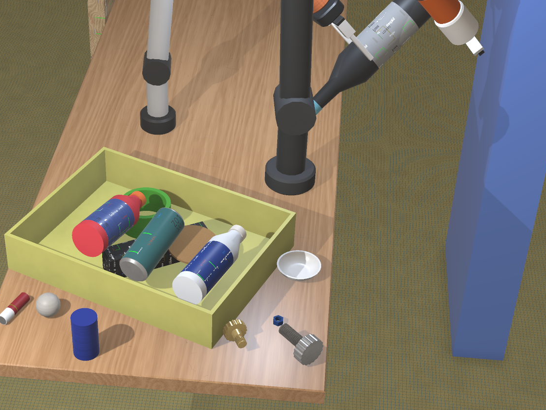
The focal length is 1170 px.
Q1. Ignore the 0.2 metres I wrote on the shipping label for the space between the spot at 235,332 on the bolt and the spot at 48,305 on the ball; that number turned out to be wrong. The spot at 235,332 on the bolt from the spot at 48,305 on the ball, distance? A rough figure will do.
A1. 0.3 metres

